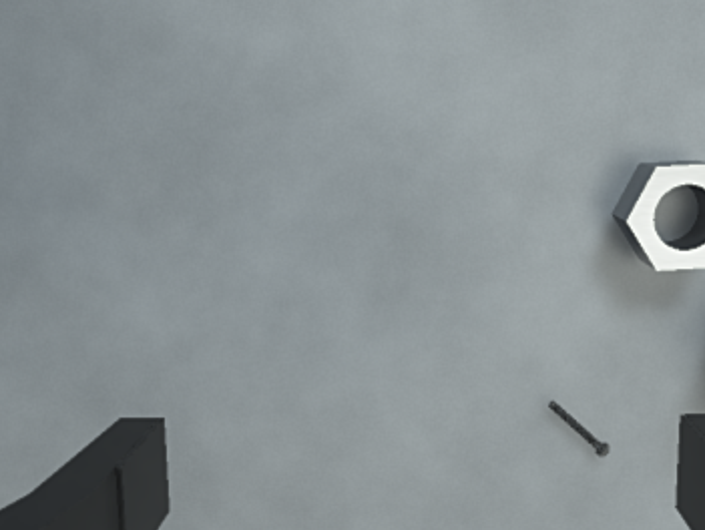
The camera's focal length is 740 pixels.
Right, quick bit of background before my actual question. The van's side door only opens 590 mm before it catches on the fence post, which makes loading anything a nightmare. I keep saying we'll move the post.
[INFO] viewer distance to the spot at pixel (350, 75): 232 mm
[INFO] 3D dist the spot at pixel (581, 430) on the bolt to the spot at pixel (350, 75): 140 mm
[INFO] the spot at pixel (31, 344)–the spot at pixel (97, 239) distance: 42 mm
